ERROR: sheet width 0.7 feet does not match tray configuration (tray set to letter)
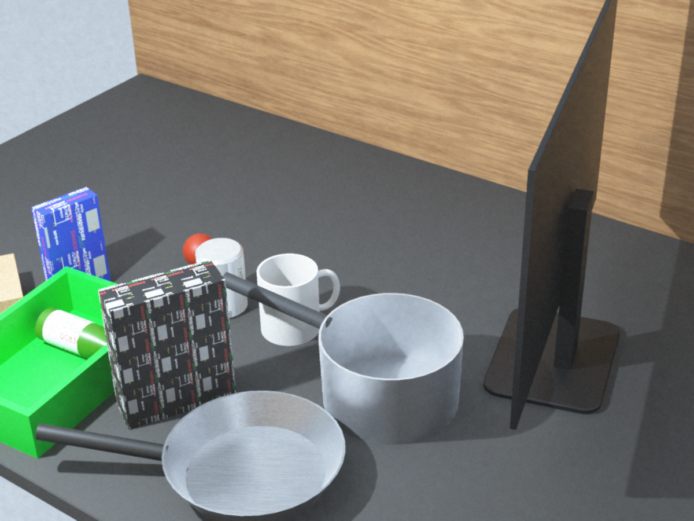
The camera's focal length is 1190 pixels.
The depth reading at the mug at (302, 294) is 5.8 feet.
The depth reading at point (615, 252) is 6.6 feet.
